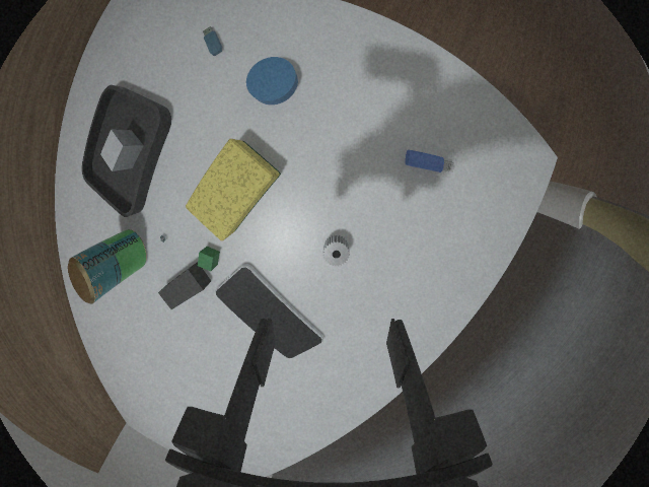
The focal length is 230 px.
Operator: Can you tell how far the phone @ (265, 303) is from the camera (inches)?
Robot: roughly 11.3 inches
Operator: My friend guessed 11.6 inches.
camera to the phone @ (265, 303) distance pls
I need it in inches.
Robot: roughly 11.3 inches
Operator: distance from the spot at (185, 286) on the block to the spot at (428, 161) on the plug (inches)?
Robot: roughly 13.2 inches
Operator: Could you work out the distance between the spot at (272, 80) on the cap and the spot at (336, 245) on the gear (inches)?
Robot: roughly 7.3 inches
